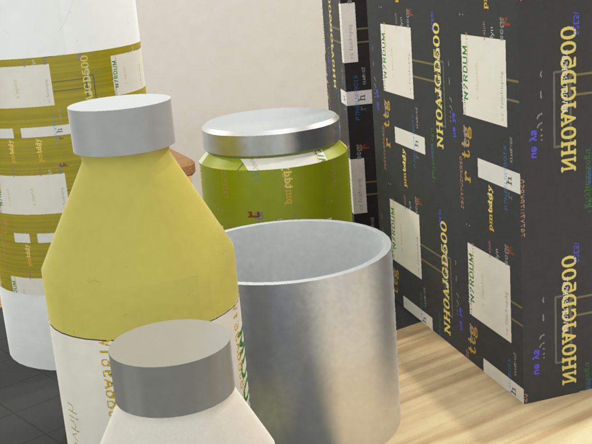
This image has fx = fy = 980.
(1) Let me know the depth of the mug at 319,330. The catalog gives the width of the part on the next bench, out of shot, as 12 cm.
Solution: about 36.3 cm
